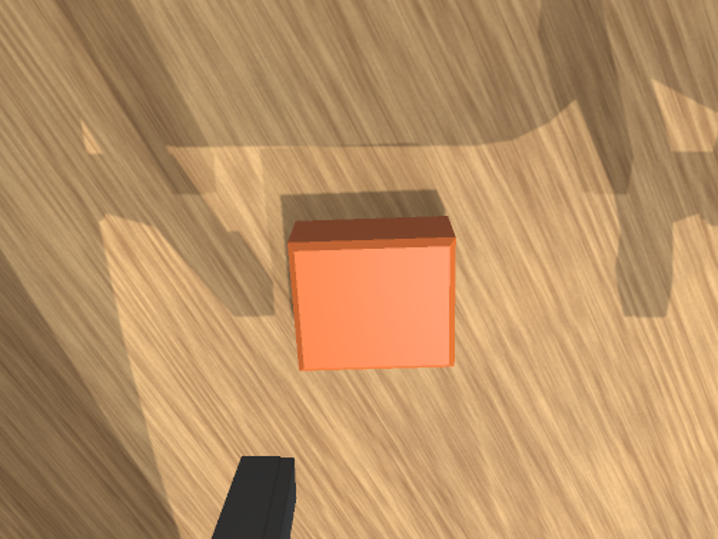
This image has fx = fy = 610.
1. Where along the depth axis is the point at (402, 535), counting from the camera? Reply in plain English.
About 17.1 cm.
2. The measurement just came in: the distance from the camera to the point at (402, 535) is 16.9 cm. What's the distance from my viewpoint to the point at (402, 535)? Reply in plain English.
The camera is 16.9 cm from the point at (402, 535).
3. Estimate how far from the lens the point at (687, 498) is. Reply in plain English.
16.2 cm from the camera.
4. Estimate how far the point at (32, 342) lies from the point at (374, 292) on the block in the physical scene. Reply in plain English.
It comes to 8.6 cm.
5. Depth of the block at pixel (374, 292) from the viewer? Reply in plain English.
It's 12.3 cm away.
